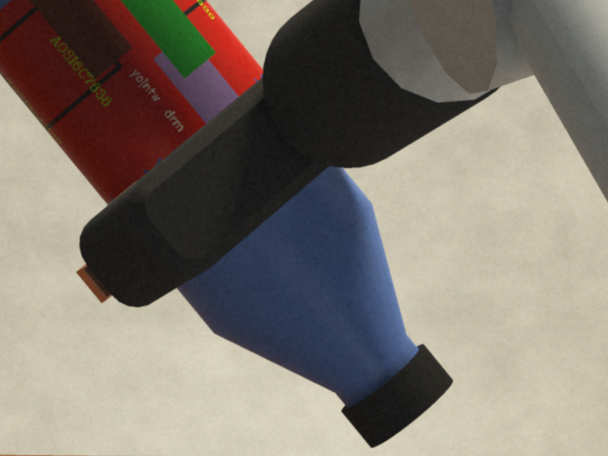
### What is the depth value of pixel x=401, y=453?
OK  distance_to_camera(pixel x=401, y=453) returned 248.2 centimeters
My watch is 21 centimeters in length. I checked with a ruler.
248.2 centimeters.

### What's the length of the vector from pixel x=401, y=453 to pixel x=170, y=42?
~153.8 centimeters.

